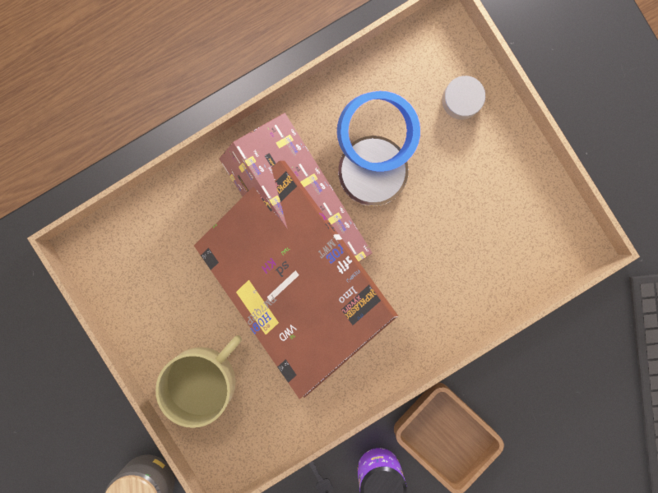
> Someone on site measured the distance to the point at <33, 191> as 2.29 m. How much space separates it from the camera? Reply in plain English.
Measured from the camera, the point at <33, 191> is 2.29 m away.
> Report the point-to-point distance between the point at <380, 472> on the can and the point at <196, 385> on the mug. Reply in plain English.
From the point at <380, 472> on the can to the point at <196, 385> on the mug it is 0.27 m.
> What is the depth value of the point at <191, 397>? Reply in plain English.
The distance from the camera to the point at <191, 397> is 1.52 m.
